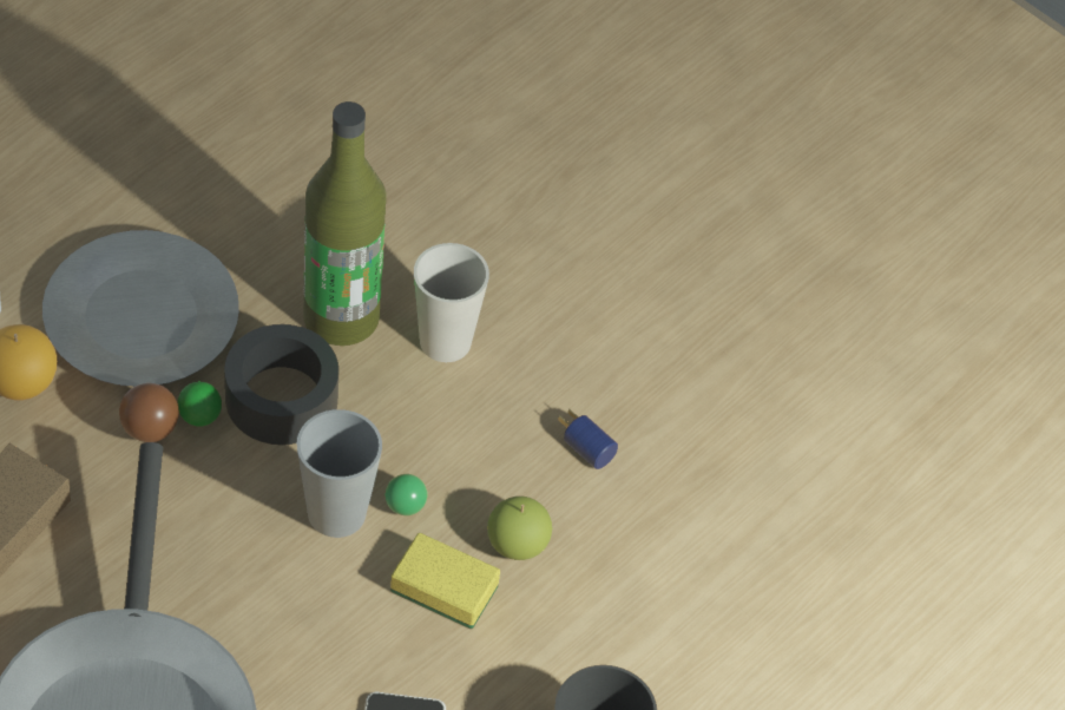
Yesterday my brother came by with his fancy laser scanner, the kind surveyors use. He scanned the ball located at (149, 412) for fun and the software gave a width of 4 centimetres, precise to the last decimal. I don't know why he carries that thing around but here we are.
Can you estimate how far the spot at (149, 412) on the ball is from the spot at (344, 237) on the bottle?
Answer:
18 centimetres
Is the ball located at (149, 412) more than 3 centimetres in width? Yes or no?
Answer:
yes
